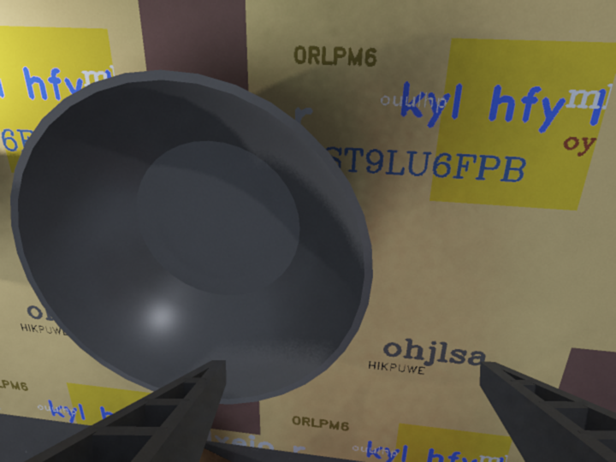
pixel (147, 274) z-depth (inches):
8.8
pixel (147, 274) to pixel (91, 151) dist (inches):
2.5
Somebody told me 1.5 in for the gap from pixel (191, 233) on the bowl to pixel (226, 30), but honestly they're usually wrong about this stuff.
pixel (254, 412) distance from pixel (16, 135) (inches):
7.1
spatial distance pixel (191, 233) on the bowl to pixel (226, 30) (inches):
3.5
